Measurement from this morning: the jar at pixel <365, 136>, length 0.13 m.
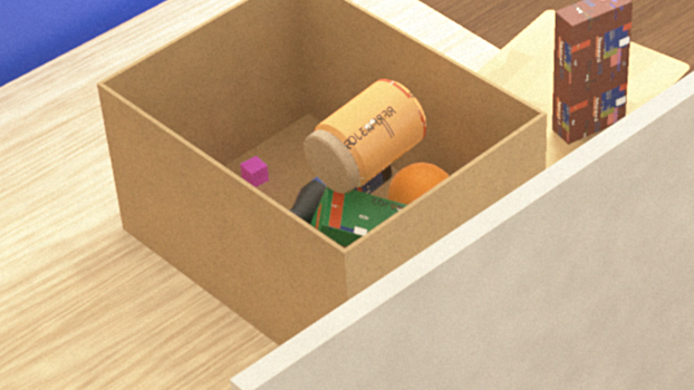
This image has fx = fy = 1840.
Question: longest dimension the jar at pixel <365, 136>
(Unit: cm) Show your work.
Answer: Physical size ≈ 13.0 cm, as given
So the length is 13.0 cm.
